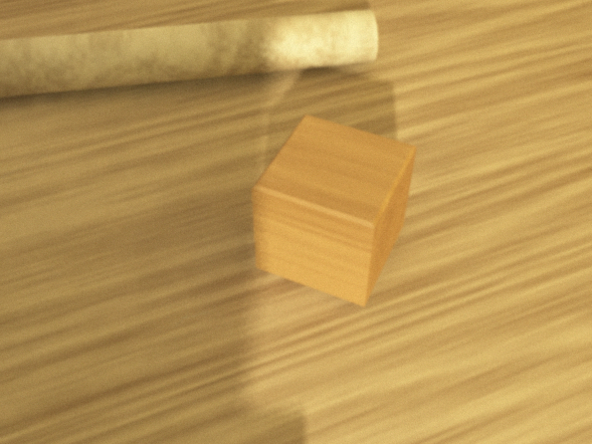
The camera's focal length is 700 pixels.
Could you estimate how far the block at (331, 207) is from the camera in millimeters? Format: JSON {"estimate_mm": 221}
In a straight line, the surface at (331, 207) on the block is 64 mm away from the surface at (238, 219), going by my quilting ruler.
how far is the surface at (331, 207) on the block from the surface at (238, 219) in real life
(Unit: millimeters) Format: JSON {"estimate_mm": 64}
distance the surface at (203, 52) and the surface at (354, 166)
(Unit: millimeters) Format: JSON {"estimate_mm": 120}
